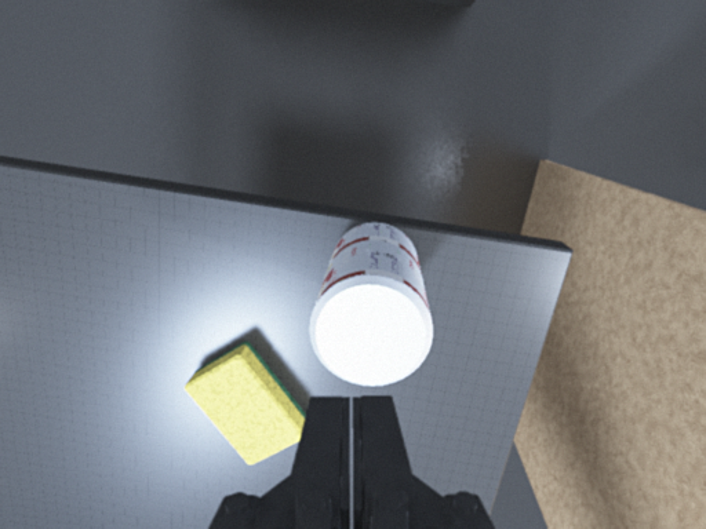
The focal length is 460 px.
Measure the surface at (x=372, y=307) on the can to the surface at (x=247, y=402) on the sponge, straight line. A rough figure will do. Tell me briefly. I'd say 19 centimetres.
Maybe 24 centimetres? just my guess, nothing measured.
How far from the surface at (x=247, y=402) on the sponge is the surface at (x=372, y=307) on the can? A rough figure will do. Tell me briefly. Around 19 centimetres, point to point.
